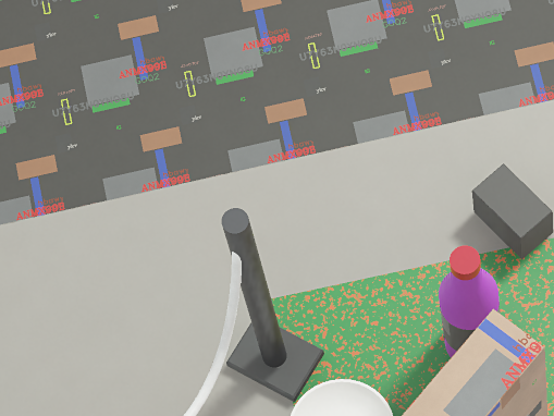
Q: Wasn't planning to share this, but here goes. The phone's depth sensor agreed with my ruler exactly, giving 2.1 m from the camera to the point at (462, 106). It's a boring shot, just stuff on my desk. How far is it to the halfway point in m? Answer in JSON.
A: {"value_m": 1.05}
